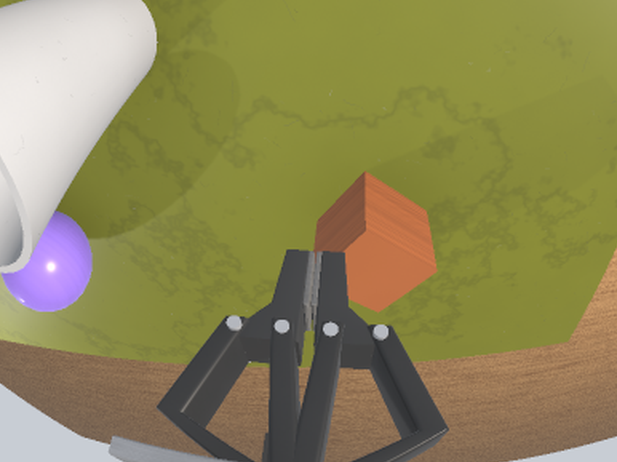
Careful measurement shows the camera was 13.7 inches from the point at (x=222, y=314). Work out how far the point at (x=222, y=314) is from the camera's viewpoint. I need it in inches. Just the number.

13.7

